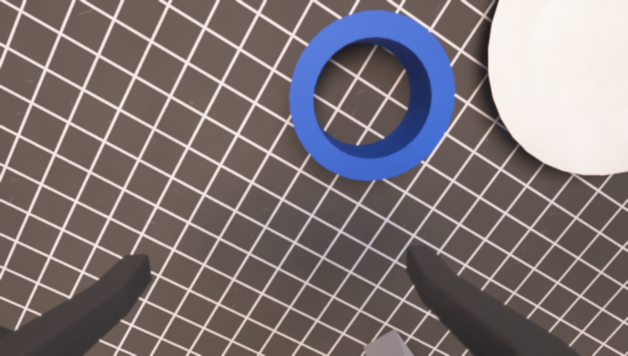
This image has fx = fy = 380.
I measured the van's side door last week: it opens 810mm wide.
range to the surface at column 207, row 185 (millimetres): 301
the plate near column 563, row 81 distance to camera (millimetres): 287
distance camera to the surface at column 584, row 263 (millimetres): 336
